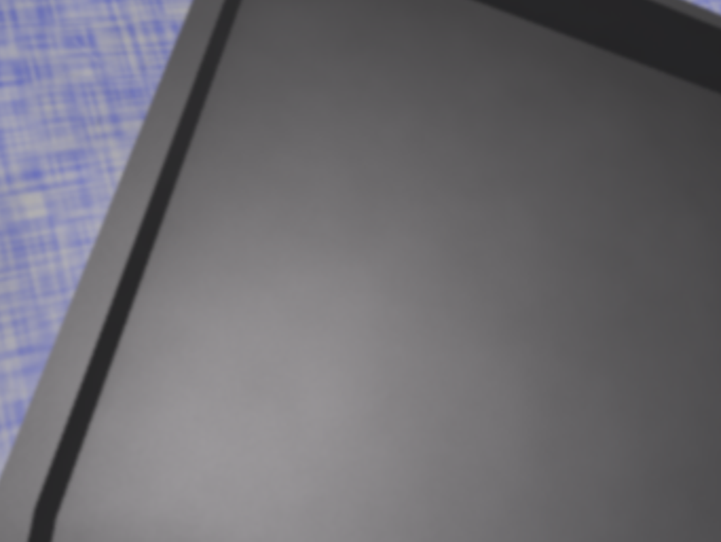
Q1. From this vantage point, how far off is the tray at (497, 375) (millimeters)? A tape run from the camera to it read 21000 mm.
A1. That 21000 mm doesn't fit this picture. I'd estimate 176 mm.

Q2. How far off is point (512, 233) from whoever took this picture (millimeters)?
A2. It's roughly 193 mm from the lens.

